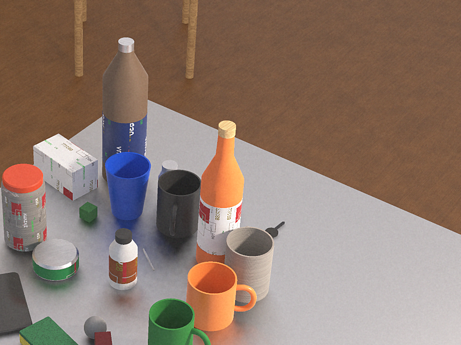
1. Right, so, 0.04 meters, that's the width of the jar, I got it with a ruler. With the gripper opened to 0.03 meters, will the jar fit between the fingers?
nope
